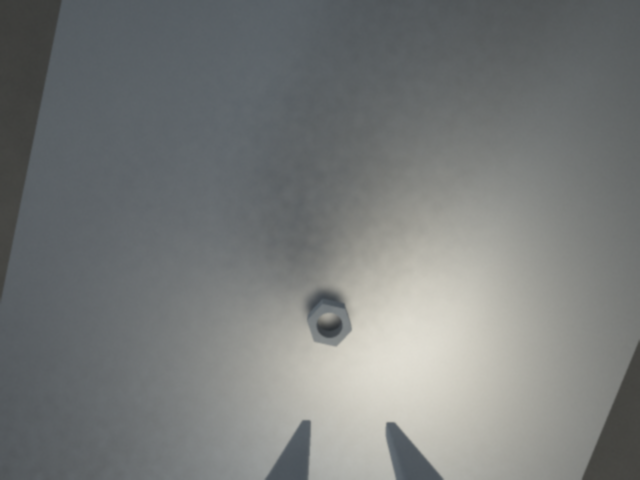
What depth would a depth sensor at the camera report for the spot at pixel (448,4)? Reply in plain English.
Somewhere near 7.4 in.

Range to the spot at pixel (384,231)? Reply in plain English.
Roughly 7.9 in.

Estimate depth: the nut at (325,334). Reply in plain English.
The camera is 7.9 in from the nut at (325,334).

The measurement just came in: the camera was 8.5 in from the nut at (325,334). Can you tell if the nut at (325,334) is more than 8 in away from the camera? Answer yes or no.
yes

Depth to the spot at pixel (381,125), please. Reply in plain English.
The depth is 8.2 in.

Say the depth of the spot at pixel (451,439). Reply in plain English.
It's 9 in away.

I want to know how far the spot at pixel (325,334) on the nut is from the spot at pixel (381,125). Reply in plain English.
Straight line: 4.4 in.

